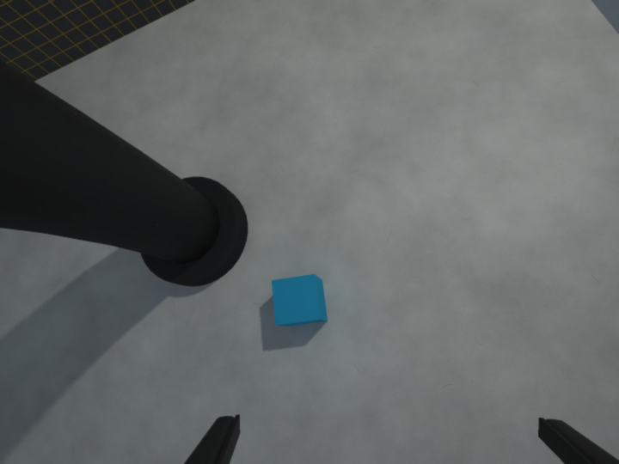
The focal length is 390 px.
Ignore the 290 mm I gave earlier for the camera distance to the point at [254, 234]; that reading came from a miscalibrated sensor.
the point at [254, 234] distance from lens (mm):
319
